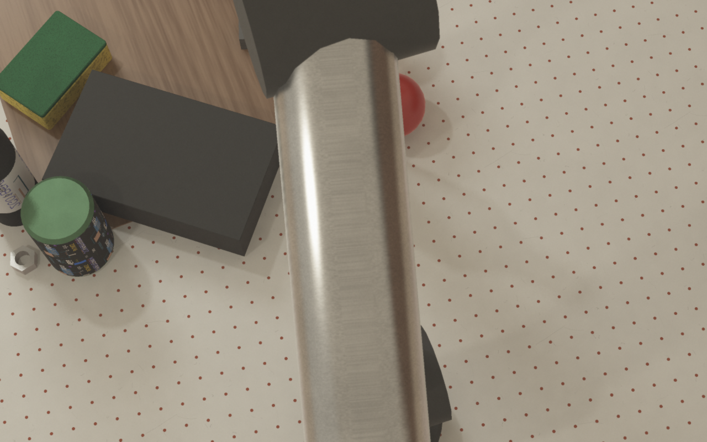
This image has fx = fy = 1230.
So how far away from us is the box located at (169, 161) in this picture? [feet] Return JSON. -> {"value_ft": 4.3}
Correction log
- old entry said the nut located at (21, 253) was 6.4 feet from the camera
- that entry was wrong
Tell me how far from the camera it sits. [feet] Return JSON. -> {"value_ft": 4.4}
